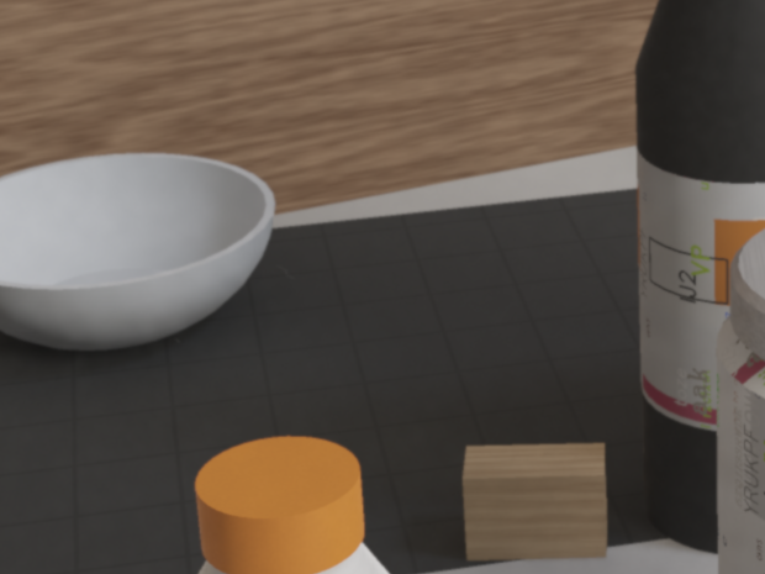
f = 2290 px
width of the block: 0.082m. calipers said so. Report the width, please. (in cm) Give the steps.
True size ≈ 8.2 cm (given)
There's nothing to calculate: the width is 8.2 cm.
